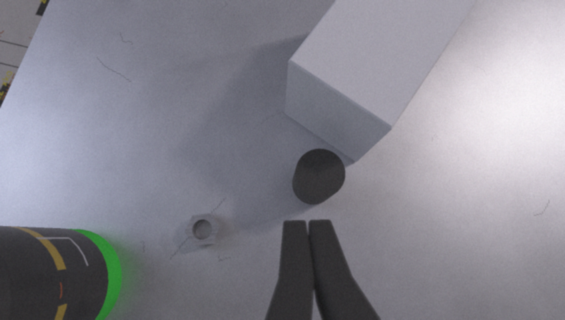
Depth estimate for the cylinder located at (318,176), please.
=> 16.2 centimetres
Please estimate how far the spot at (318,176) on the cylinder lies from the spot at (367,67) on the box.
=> 5.4 centimetres
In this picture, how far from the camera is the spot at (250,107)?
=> 20.6 centimetres
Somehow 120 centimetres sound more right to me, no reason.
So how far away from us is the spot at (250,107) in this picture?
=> 20.6 centimetres
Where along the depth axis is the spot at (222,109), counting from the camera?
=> 20.5 centimetres
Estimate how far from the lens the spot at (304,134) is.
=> 20.3 centimetres
